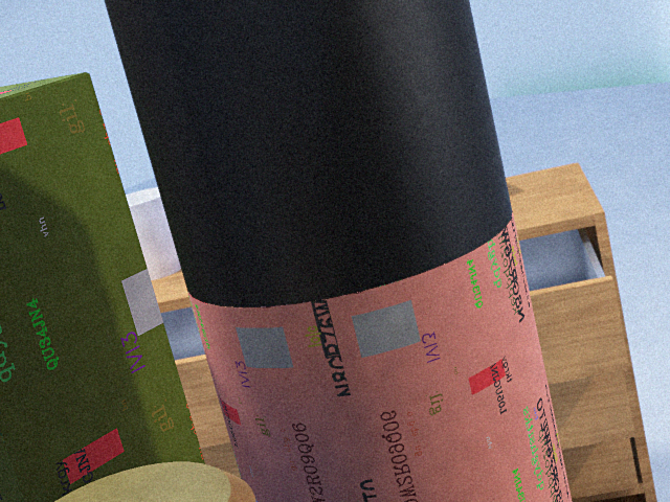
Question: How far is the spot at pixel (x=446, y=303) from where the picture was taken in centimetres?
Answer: 26.8 cm

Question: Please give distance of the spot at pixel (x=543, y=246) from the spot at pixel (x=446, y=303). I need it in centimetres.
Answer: 114.7 cm

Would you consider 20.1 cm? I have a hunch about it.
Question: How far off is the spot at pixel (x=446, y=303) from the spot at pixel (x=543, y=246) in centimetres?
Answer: 114.7 cm

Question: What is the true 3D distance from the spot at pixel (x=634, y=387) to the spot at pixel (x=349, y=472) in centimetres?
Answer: 113.4 cm

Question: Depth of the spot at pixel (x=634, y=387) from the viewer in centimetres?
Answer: 134.7 cm

